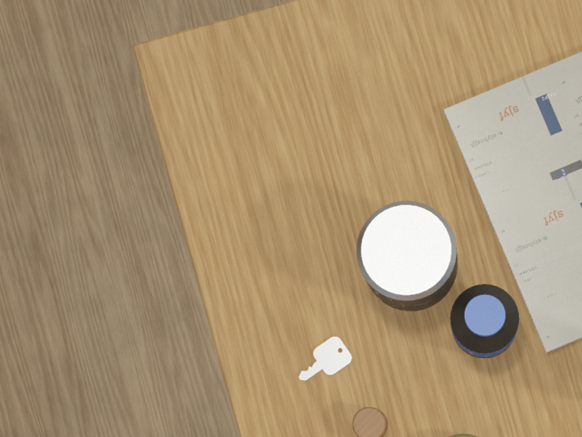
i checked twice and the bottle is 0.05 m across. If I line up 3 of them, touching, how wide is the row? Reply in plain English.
That would be 0.15 m.

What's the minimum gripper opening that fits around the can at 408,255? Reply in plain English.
0.07 m wide.

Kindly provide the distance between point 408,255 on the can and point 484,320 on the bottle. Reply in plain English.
0.07 m

